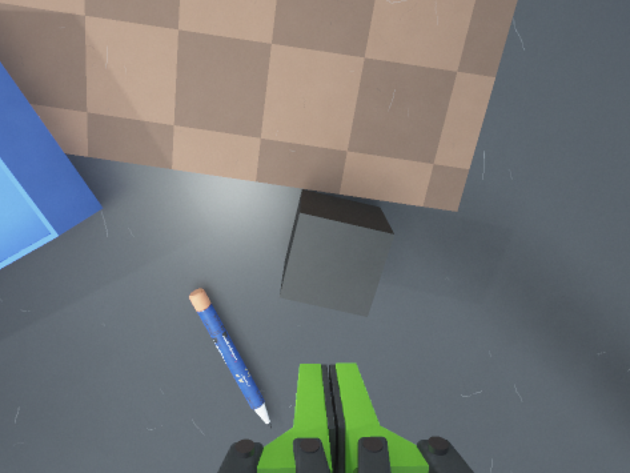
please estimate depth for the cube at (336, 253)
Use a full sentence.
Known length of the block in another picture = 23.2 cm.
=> The scene depth at the cube at (336, 253) is 22.7 cm.
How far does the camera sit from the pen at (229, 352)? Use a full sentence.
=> The depth of the pen at (229, 352) is 29.5 cm.
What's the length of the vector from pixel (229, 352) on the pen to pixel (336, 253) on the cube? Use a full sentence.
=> Measured in 3D, the distance from pixel (229, 352) on the pen to pixel (336, 253) on the cube is 12 cm.
